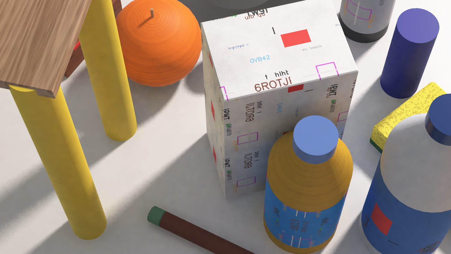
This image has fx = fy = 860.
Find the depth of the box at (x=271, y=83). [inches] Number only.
22.5

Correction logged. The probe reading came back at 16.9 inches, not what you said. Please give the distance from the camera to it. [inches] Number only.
16.9

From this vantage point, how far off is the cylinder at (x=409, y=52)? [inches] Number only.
20.4

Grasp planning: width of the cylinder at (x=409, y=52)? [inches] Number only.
1

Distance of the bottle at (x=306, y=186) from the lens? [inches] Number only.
17.4

